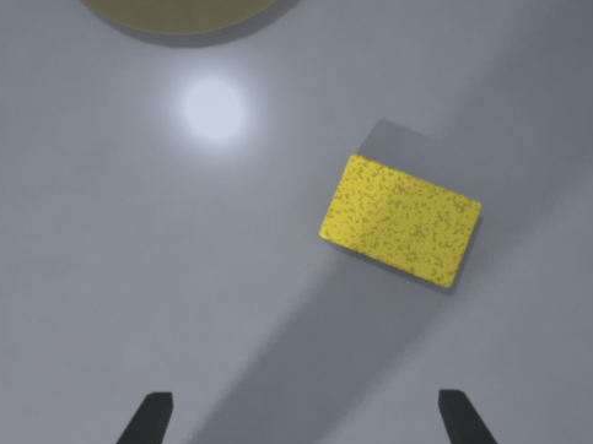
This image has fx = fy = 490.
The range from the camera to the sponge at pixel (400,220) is 38.1 cm.
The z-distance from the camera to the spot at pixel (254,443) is 40.4 cm.
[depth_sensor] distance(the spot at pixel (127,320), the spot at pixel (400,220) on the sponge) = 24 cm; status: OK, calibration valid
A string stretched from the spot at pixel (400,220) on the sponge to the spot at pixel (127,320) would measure 24 cm.
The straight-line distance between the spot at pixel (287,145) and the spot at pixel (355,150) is 5.7 cm.
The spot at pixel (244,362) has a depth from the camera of 40.5 cm.
